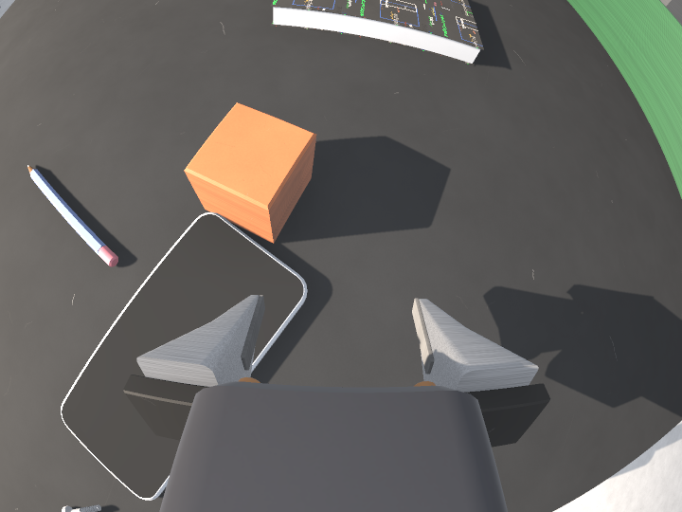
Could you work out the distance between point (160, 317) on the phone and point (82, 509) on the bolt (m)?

Estimated: 0.139 m.

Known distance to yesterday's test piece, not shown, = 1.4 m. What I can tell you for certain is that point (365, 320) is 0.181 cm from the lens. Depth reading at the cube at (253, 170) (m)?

0.146 m from the camera.

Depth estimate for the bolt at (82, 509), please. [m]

The depth is 0.116 m.

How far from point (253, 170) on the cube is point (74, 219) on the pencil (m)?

I get 0.131 m.

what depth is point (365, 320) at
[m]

About 0.181 m, going by the photo. Is 0.181 cm a typo?

